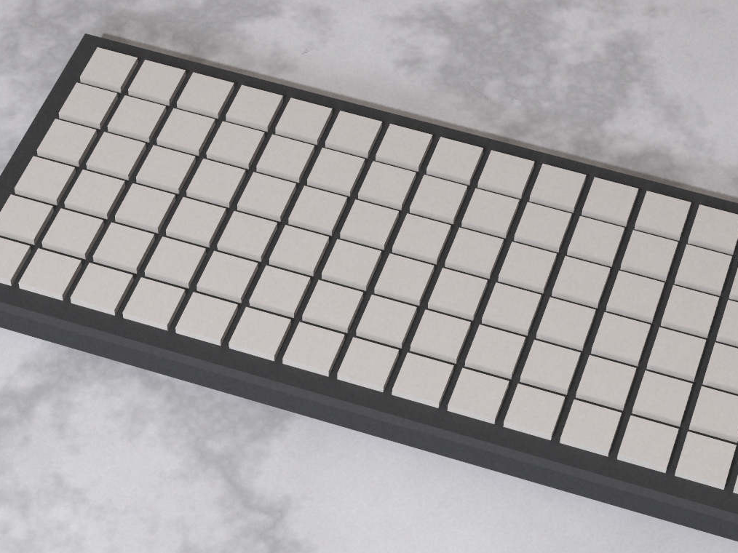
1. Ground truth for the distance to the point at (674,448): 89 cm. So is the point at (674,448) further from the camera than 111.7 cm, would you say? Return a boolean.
False
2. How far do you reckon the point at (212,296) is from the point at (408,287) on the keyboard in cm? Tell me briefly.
8.4 cm
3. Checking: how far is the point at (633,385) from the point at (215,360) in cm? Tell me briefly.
It comes to 17.5 cm.
